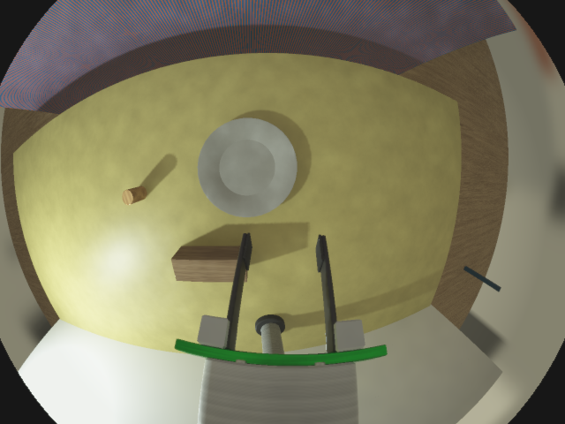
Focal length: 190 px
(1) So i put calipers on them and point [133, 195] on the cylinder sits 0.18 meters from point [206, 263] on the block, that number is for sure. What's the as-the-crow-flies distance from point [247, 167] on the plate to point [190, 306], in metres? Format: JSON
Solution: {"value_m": 0.35}
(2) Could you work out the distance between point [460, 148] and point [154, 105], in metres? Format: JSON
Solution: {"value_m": 0.816}
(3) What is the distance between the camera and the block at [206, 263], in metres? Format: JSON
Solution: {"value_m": 0.306}
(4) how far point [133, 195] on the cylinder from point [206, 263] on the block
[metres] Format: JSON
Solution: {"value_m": 0.18}
